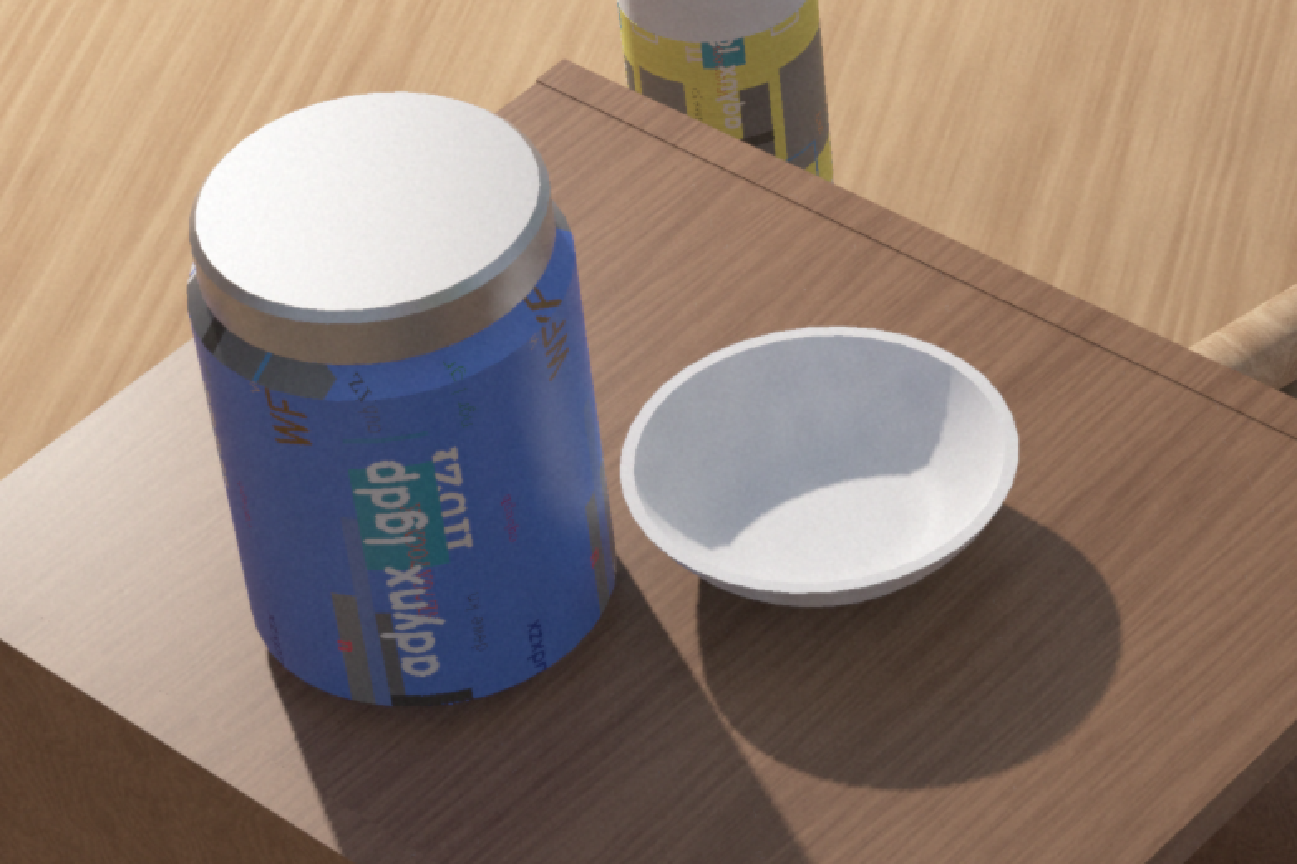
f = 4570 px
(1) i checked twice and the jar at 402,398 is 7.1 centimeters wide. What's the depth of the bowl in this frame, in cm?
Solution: About 91.1 centimeters
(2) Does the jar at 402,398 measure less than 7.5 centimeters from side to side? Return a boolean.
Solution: True
